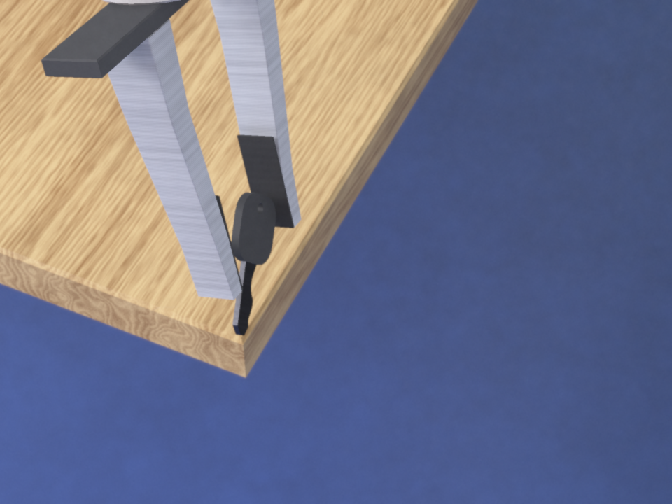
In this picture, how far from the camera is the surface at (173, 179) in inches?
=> 22 inches from the camera.
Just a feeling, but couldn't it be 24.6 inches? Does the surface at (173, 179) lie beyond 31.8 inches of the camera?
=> No.
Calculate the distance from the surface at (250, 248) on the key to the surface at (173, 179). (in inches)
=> approx 2.2 inches
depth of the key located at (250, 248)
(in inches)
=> About 23.8 inches from the camera.
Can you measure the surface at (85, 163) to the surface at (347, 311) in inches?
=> approx 31.6 inches
